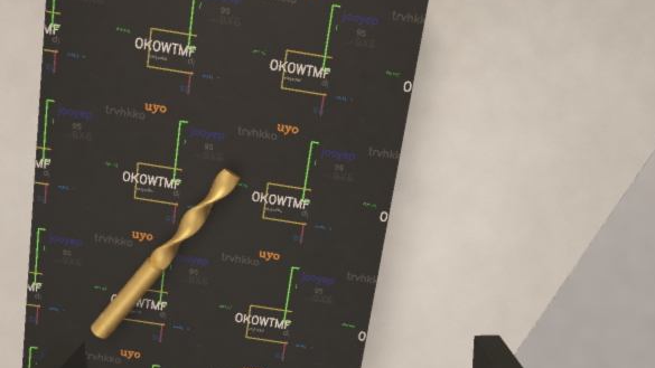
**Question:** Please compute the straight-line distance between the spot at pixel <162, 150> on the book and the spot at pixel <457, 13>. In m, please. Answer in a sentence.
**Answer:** Measured point to point, the spot at pixel <162, 150> on the book and the spot at pixel <457, 13> are 0.14 metres apart.

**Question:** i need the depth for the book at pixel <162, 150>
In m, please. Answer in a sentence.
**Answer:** The book at pixel <162, 150> sits 0.199 metres from the camera.

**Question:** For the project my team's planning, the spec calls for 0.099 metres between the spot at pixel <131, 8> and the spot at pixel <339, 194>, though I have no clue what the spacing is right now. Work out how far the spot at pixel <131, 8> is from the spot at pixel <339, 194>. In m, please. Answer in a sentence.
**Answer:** The 3D distance between the spot at pixel <131, 8> and the spot at pixel <339, 194> comes to 0.107 metres.

